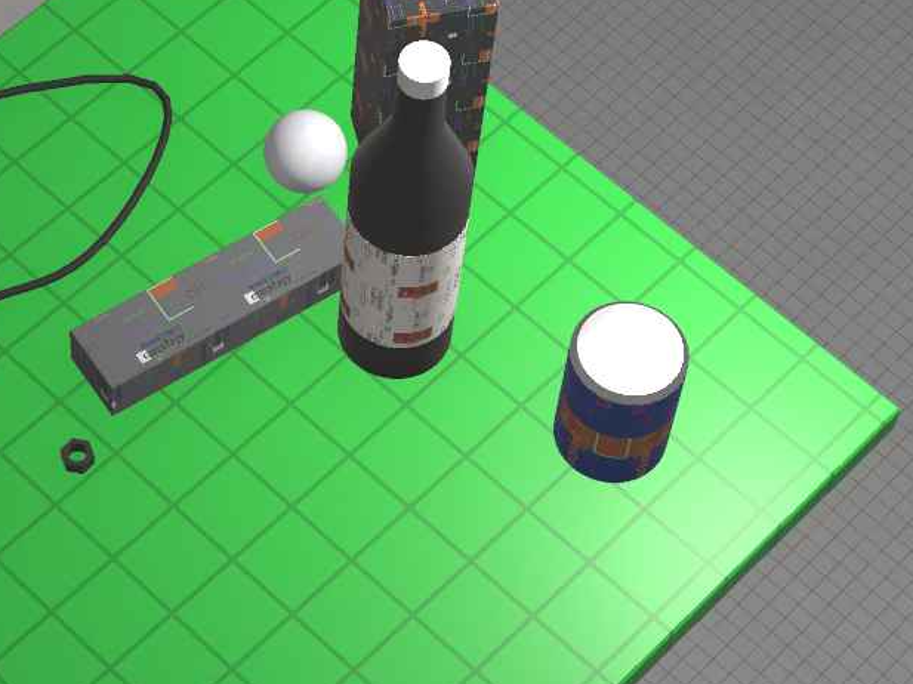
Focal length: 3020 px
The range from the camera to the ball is 2.02 m.
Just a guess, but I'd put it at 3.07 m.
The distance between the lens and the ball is 2.02 m.
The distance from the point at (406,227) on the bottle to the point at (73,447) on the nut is 0.28 m.
